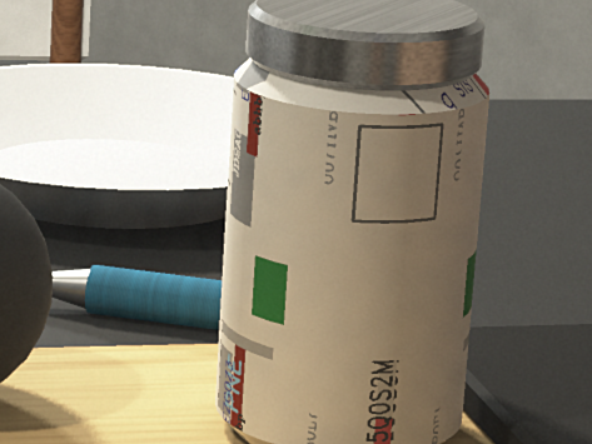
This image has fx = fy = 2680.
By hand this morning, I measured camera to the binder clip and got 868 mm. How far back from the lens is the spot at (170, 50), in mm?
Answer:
4547 mm
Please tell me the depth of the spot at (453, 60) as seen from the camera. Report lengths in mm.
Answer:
690 mm
